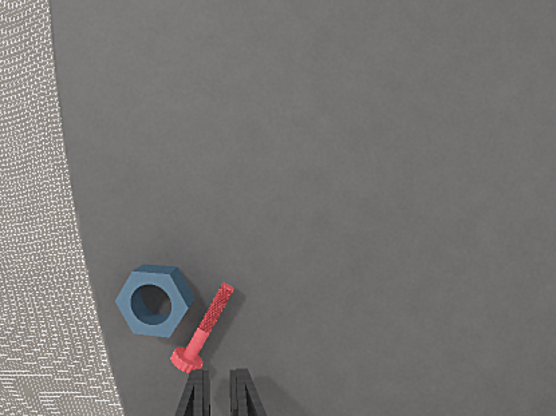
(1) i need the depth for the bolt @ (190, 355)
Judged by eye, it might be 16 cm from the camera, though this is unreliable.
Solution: 12.7 cm.
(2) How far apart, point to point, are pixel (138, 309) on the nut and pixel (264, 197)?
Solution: 5.1 cm.
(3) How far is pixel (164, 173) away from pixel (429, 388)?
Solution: 11 cm.
